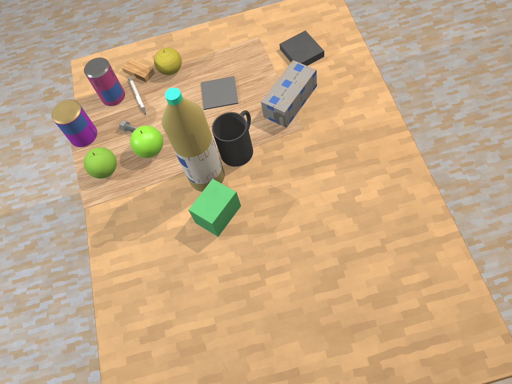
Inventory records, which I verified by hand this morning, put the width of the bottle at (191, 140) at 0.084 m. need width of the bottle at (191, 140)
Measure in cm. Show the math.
Physical span: about 8.4 cm (your figure)
Answer: 8.4 cm
